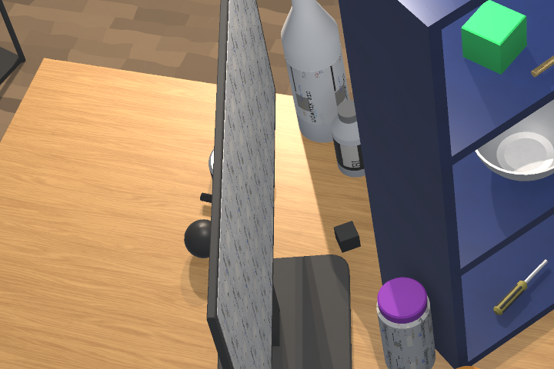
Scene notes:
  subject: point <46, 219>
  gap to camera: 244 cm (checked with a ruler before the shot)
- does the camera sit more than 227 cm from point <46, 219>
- Yep
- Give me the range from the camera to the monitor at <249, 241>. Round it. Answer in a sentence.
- The monitor at <249, 241> sits 191 cm from the camera.
